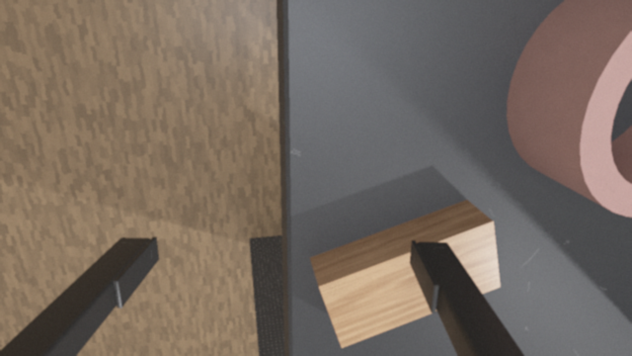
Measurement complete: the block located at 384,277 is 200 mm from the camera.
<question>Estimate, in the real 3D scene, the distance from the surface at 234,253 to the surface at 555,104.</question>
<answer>1087 mm.</answer>
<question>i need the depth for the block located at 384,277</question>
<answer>200 mm.</answer>
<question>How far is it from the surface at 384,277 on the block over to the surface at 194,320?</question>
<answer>1185 mm.</answer>
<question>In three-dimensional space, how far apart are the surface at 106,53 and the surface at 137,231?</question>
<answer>464 mm.</answer>
